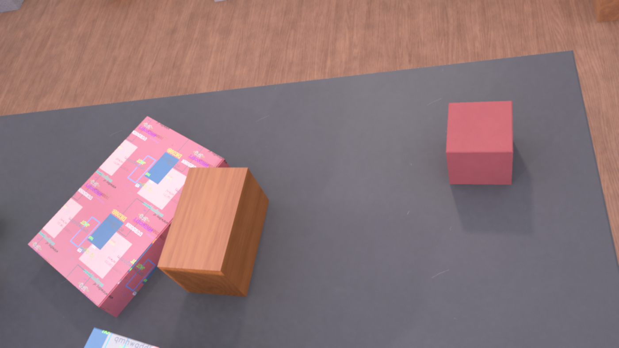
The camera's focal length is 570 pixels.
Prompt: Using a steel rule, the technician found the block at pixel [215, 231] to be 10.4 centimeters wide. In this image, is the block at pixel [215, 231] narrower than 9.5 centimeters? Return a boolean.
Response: False

